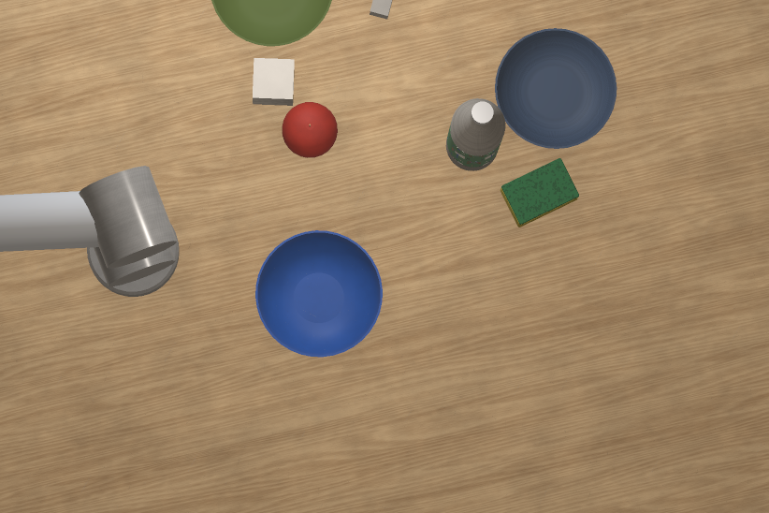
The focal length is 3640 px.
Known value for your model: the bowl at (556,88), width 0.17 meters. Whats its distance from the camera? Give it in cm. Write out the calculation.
Real size = 17.0 cm (given)
Endpoints: (495, 88), (616, 88)
Apparent size = 616 − 495 = 121 px
Depth = focal length × real size ÷ apparent size = 3640 × 17.0 ÷ 121 = 511.4 cm
